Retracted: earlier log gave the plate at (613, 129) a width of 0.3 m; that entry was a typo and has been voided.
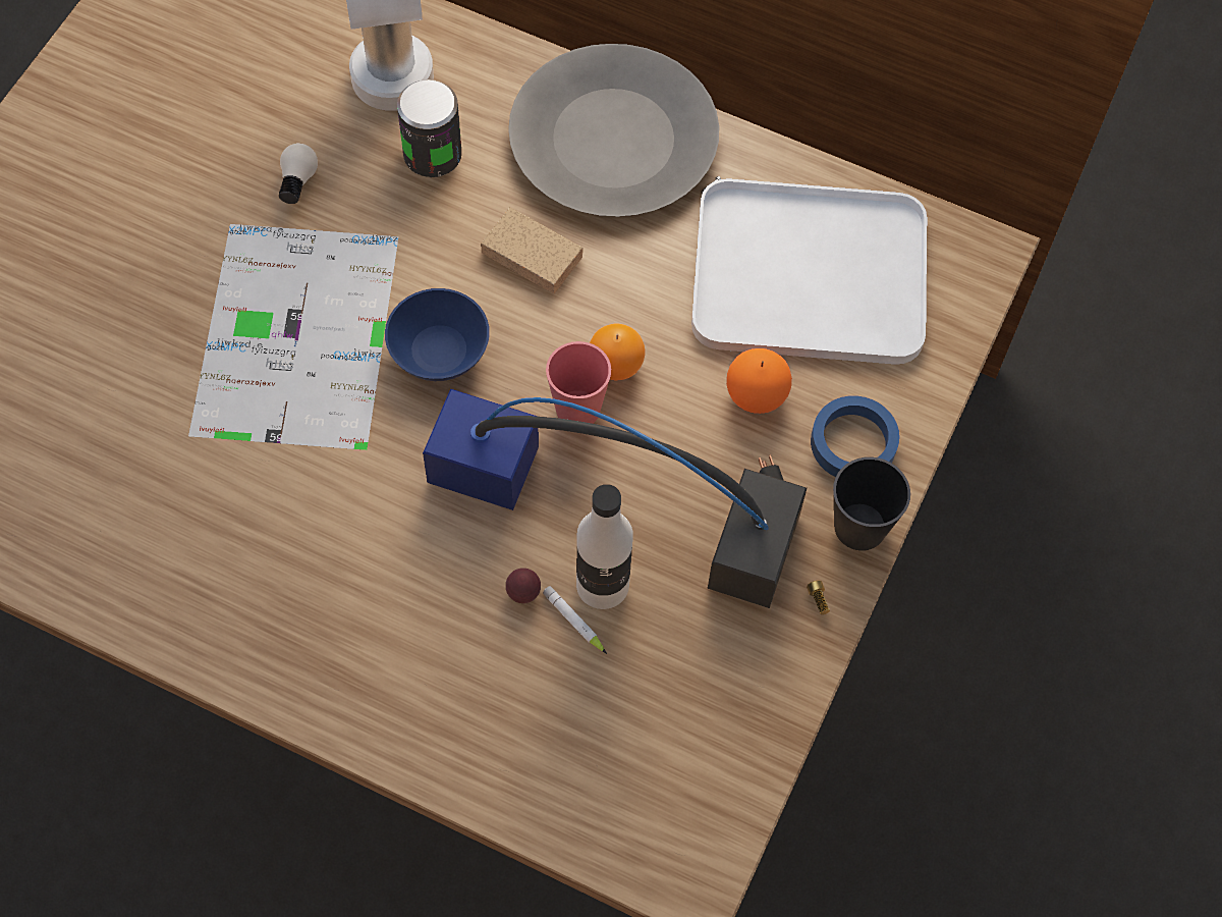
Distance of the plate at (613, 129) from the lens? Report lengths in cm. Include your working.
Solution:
Actual size: about 26.6 cm
Edge pixels: (508, 129), (718, 129)
Size in pixels = 718 - 508 = 210 px
Focal length: about 1910 px
Depth = focal length * actual size / size in pixels = 1910 * 26.6 / 210 = 241.9 cm
